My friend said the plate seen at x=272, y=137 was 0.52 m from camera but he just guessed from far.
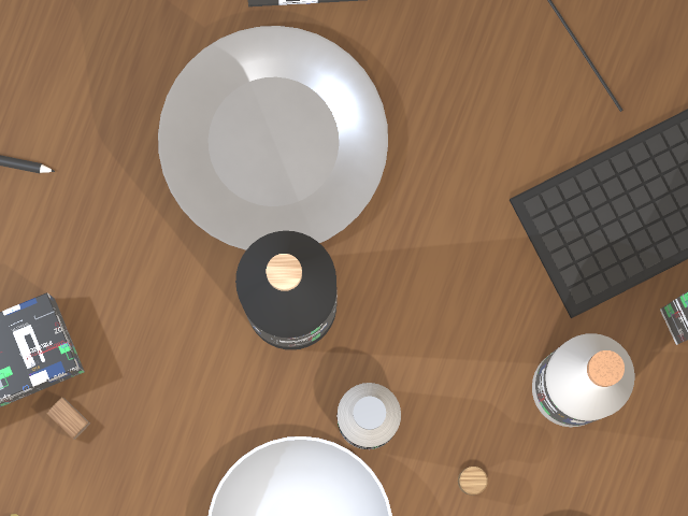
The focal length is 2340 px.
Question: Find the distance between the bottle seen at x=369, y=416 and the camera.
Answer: Maybe 2.12 m.

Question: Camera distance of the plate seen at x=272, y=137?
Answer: Estimated at 2.28 m.

